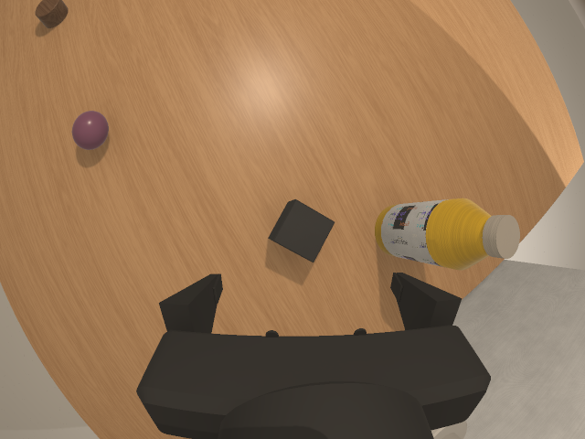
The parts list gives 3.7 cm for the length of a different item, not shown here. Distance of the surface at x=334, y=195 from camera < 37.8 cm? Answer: Yes.
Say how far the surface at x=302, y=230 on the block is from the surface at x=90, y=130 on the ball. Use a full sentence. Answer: As the crow flies, the surface at x=302, y=230 on the block to the surface at x=90, y=130 on the ball is 22.1 cm.
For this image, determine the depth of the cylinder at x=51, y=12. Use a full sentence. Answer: The depth of the cylinder at x=51, y=12 is 20.5 cm.
